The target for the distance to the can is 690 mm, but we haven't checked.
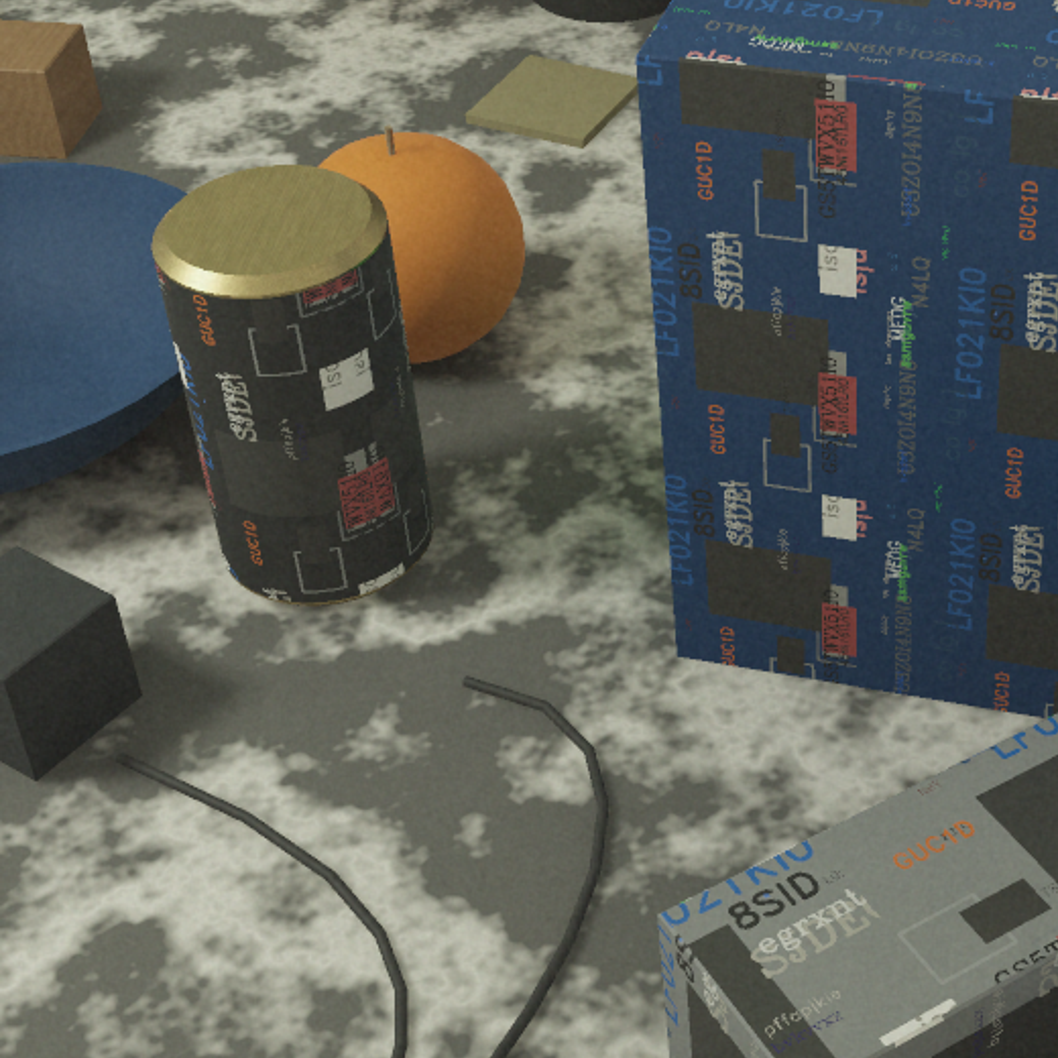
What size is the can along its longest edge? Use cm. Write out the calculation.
Depth ≈ 67.2 cm
Endpoints: (259, 167), (327, 605)
Size in the image = √((327 − 259)² + (605 − 167)²) = 443 px
Focal length ≈ 2260 px
Real size = depth × size in the image / focal length = 67.2 × 443 / 2260 = 13.2 cm
